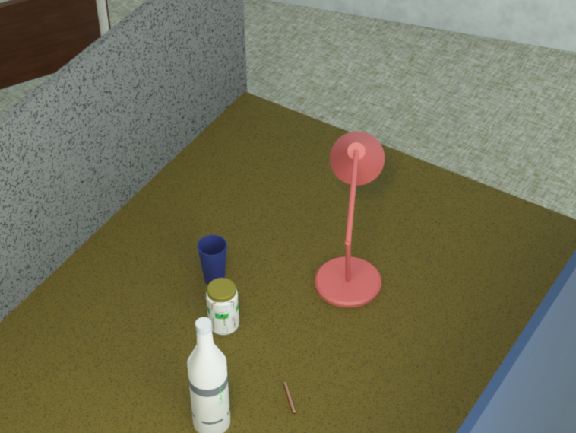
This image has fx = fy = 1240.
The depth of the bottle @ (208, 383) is 7.9 feet.
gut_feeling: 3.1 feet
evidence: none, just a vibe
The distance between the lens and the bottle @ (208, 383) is 7.9 feet.
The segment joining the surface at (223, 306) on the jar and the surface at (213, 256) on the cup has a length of 0.5 feet.
